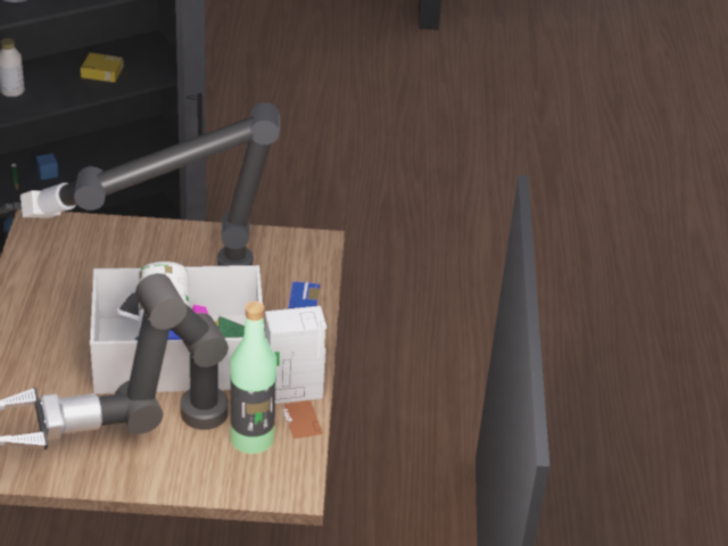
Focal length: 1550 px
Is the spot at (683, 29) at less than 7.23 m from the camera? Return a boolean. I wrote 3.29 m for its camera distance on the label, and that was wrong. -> true
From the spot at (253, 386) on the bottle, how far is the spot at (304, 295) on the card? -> approx. 0.46 m
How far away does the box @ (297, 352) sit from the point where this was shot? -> approx. 2.68 m
